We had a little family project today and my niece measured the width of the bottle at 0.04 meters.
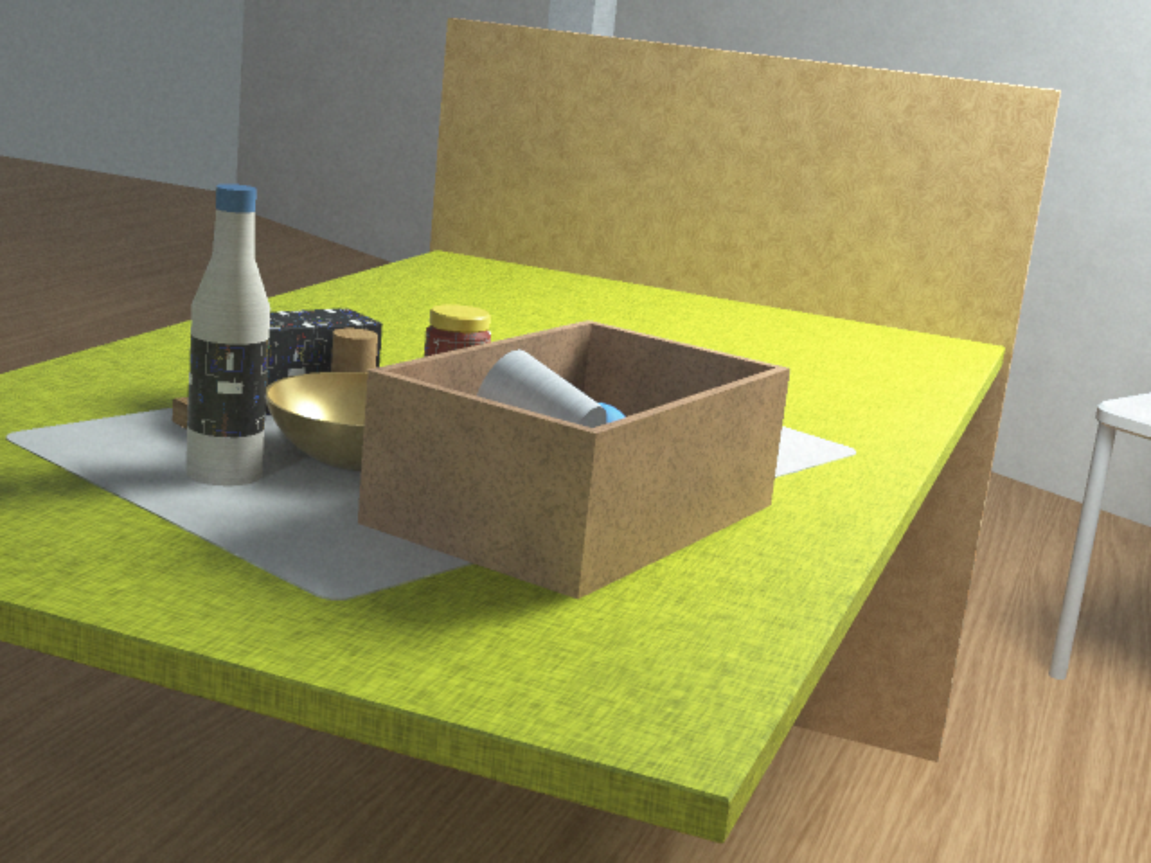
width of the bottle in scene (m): 0.04
